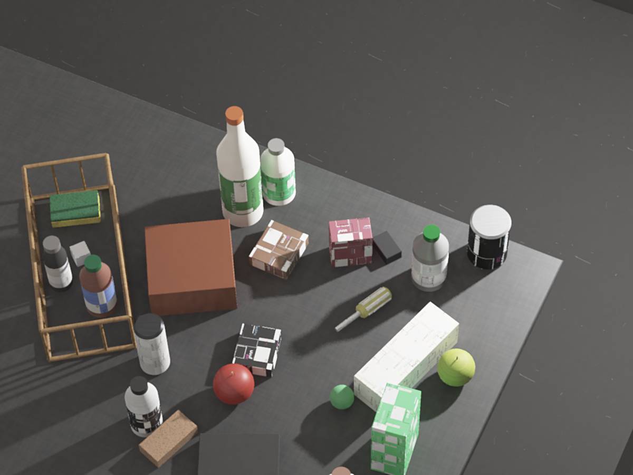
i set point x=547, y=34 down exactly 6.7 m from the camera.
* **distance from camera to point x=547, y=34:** 6.7 m
